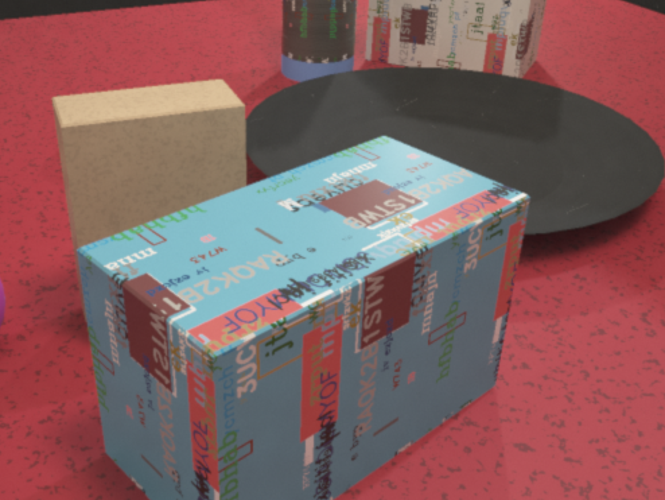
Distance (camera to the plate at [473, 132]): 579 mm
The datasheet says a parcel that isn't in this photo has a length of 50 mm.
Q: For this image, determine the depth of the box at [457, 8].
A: 672 mm
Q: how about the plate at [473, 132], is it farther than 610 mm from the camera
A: Nope
